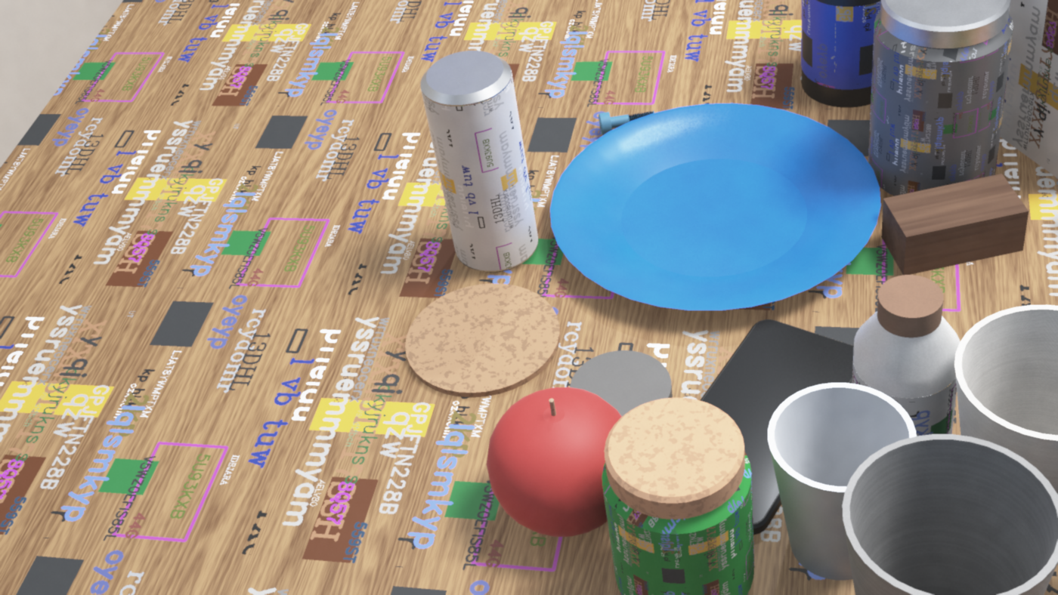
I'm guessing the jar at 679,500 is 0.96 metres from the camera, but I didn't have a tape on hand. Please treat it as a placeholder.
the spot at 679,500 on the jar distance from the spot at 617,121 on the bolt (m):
0.413
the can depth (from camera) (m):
0.82
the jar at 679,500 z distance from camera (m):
0.611
